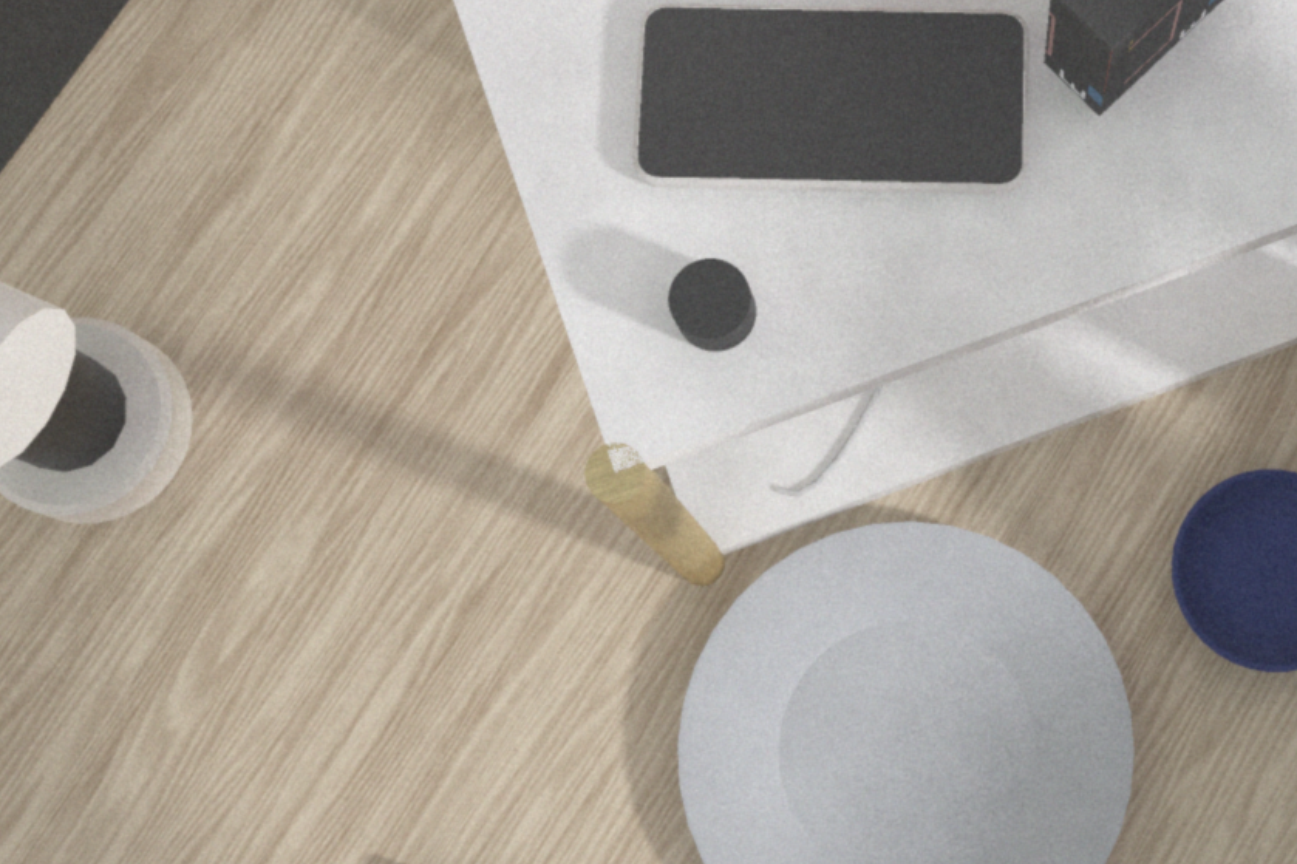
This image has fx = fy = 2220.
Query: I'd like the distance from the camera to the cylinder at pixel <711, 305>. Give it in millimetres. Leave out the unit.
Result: 766
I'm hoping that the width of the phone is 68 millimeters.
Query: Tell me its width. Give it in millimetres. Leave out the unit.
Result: 69
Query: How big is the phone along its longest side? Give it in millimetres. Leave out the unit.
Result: 140
